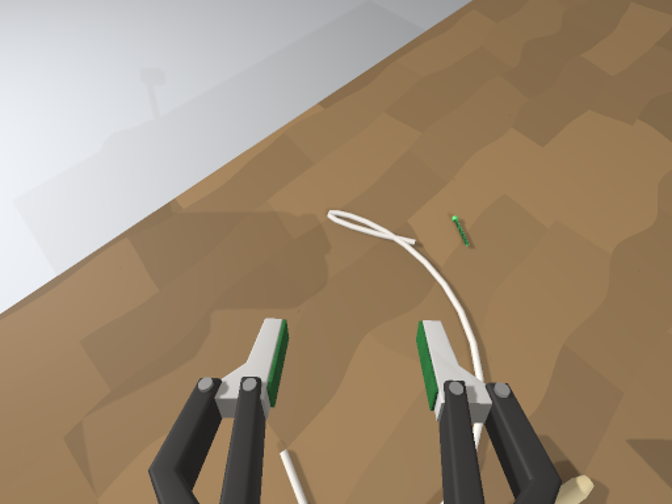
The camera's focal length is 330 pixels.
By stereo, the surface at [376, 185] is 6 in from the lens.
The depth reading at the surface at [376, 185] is 6 in.
